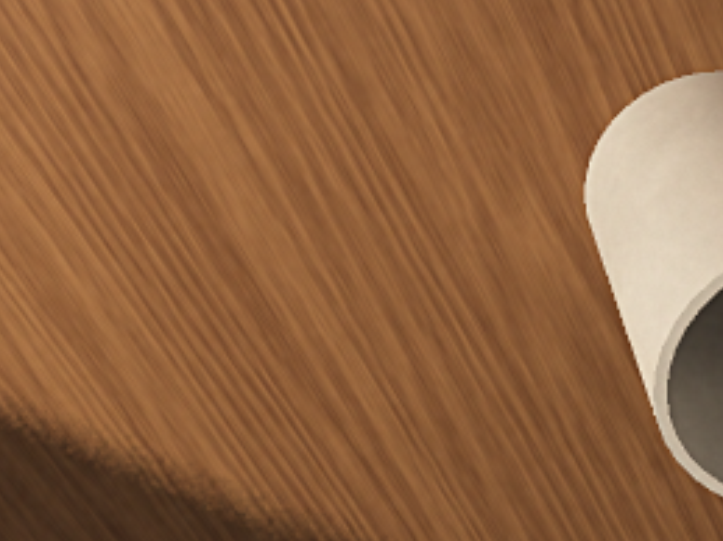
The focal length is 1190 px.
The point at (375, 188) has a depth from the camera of 36.4 cm.
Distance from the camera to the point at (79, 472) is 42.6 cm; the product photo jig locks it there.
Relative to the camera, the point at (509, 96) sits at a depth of 35.5 cm.
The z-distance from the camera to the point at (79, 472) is 42.6 cm.
